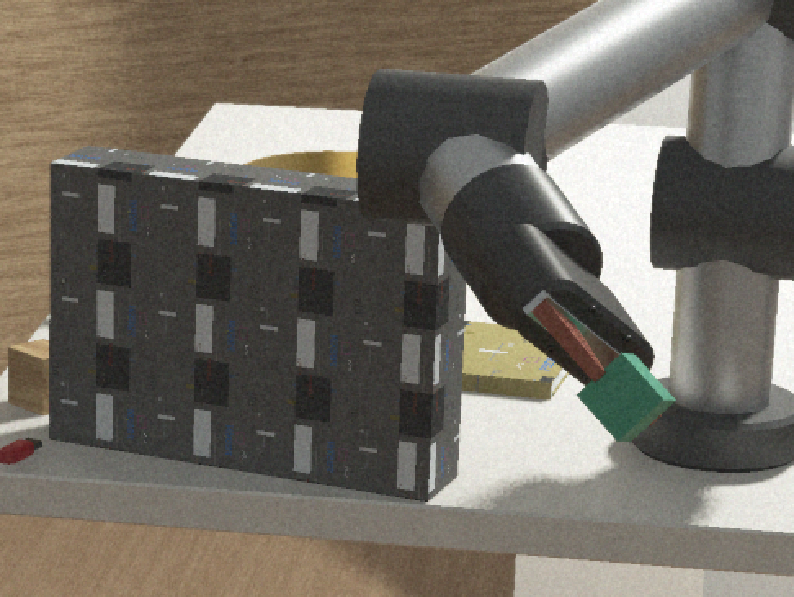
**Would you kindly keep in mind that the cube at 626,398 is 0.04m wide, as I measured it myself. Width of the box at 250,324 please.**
0.23m.

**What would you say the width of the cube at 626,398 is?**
0.04m.

